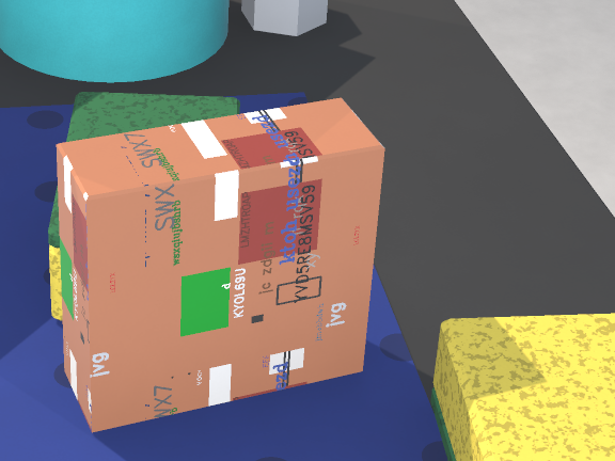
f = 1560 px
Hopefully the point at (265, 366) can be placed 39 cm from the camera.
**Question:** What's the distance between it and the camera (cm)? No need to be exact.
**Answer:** roughly 45 cm

